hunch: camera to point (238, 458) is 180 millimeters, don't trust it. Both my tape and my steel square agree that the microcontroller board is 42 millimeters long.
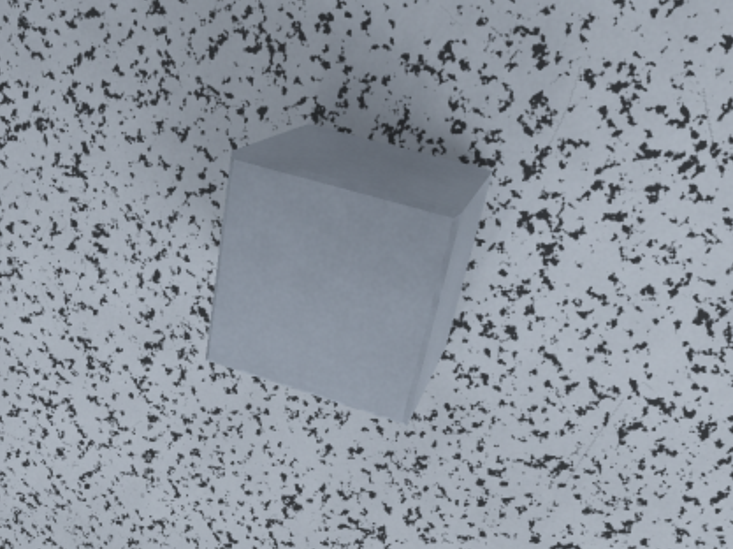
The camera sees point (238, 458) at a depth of 192 millimeters.
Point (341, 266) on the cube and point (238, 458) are 85 millimeters apart.
